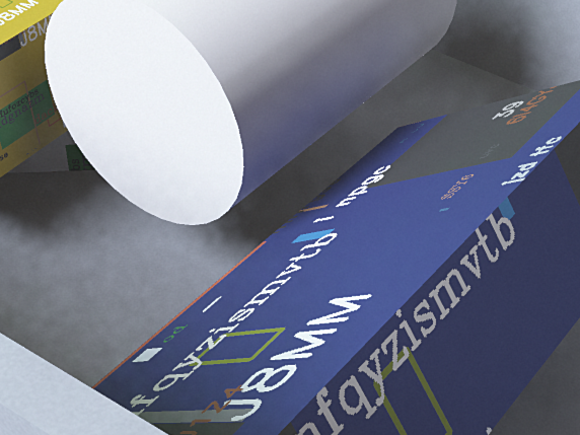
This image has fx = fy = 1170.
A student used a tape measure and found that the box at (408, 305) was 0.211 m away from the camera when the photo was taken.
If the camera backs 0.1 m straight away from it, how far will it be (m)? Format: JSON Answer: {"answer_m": 0.311}
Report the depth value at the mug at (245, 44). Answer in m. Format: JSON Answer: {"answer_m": 0.269}
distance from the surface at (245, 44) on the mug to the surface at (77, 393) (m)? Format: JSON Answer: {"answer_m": 0.133}
